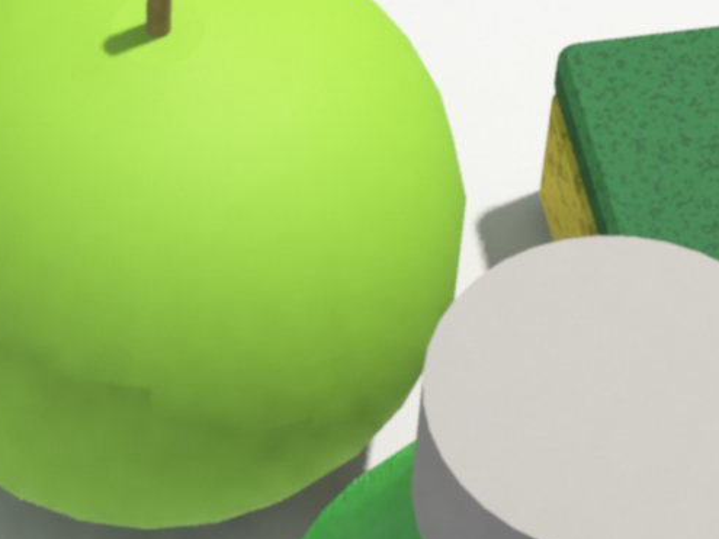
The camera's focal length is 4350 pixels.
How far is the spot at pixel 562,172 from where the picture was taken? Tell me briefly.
475 millimetres from the camera.
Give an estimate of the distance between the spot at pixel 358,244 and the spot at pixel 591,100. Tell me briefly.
Just about 52 millimetres.
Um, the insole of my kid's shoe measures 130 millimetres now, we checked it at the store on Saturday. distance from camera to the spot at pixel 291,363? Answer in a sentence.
The spot at pixel 291,363 sits about 424 millimetres away.
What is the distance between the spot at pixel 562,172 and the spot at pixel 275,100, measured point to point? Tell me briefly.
Looks like 61 millimetres.
